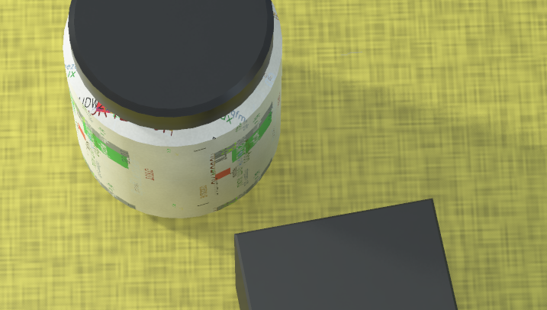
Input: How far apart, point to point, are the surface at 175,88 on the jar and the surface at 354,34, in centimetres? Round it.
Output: ~12cm
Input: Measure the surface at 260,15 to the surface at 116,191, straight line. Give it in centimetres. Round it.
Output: ~10cm
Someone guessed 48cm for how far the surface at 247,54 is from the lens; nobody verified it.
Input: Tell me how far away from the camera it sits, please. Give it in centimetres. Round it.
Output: ~82cm
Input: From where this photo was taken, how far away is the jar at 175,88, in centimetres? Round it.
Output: ~82cm
